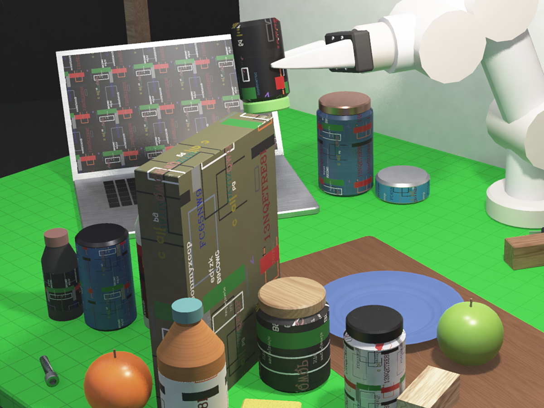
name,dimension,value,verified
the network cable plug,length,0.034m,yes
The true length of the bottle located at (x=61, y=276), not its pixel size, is 0.12m.
